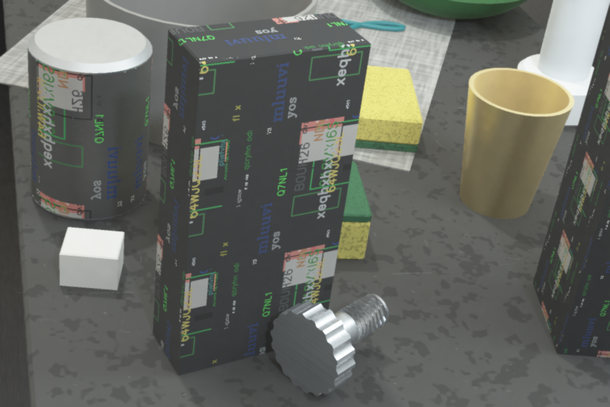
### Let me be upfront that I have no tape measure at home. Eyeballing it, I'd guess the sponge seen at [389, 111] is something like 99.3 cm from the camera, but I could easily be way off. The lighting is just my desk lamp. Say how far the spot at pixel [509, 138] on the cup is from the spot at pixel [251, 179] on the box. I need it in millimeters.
240

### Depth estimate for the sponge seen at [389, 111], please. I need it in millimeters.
790

